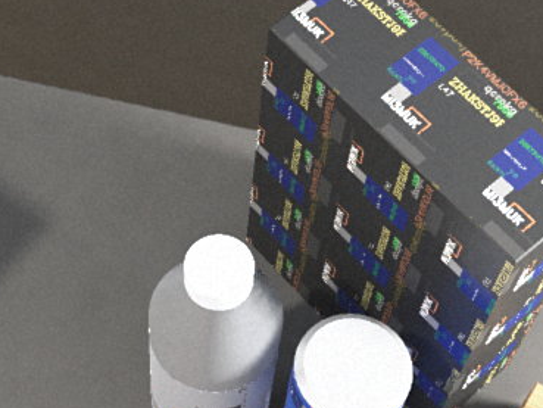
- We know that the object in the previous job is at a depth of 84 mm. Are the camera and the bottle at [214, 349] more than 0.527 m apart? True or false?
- True
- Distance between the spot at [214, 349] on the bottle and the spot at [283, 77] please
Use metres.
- 0.127 m
